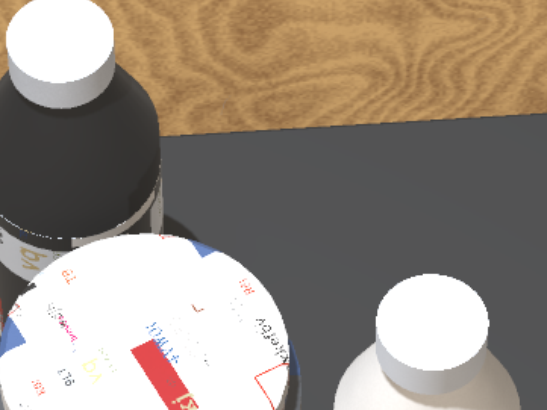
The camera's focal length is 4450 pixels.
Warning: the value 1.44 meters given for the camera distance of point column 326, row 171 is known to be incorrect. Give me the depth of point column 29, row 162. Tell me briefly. 1.26 meters or so.
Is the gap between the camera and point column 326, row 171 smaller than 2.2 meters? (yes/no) yes
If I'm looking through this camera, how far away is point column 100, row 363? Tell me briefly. Somewhere near 1.24 meters.
